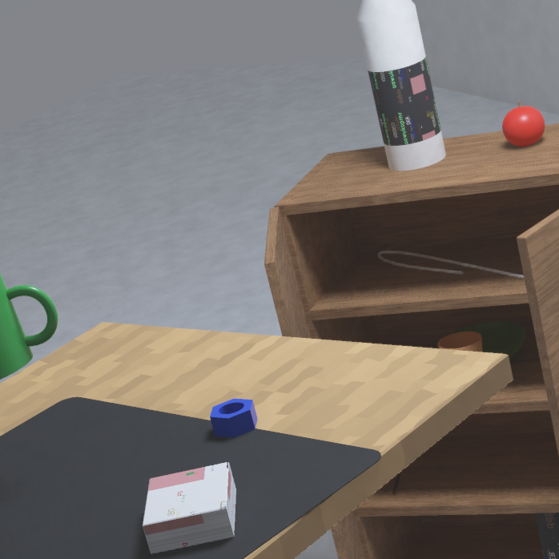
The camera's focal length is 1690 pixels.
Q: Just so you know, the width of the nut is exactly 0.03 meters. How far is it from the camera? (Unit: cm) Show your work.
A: True size = 3.0 cm (given)
Endpoints: (211, 423), (255, 412)
Size in the image = √((255 − 211)² + (423 − 412)²) = 45 px
Distance = focal length × true size ÷ size in the image = 1690 × 3.0 ÷ 45 = 112.7 cm
